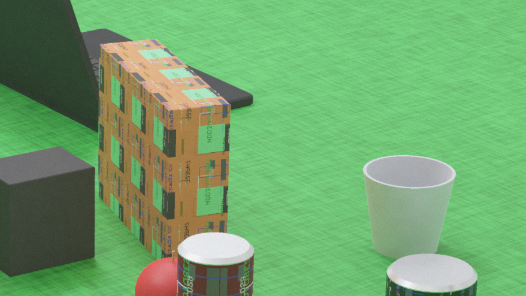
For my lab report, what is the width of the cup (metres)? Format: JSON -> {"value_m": 0.08}
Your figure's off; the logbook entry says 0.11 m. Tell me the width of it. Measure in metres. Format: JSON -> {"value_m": 0.11}
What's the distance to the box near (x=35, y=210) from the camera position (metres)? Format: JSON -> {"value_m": 3.3}
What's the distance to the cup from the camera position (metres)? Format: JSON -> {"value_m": 3.36}
